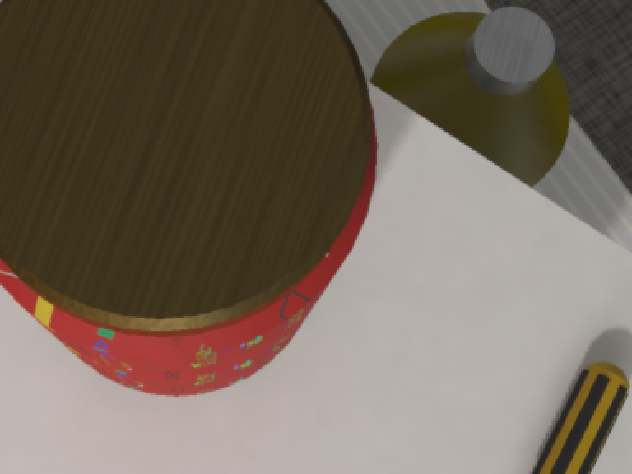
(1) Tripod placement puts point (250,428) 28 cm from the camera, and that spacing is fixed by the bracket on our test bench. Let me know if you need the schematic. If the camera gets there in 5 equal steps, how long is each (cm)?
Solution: Going by the figure you gave, it's 5.6 cm.
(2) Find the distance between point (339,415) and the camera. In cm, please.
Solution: Depth: 28.2 cm.
